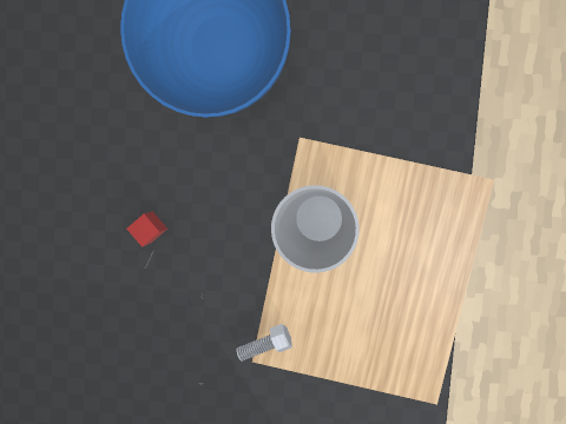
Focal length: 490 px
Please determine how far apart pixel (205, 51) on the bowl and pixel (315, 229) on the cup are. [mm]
~220 mm.
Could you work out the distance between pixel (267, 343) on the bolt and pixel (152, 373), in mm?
~143 mm.
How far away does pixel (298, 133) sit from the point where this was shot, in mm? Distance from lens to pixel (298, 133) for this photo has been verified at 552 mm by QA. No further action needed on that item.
552 mm.
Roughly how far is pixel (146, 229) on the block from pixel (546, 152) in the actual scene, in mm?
~1112 mm.
